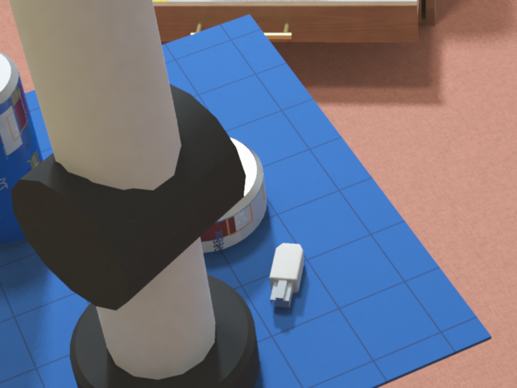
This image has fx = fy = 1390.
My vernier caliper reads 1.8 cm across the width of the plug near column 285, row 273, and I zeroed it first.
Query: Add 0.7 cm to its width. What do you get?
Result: 2.5 cm
